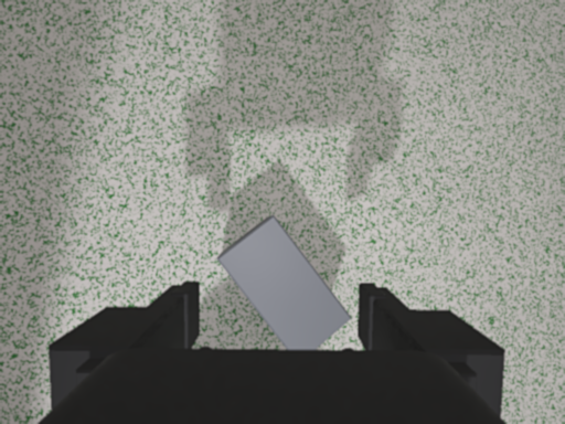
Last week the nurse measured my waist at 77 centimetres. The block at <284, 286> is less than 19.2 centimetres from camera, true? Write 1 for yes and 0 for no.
1
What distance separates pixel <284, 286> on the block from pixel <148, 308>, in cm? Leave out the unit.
7.9
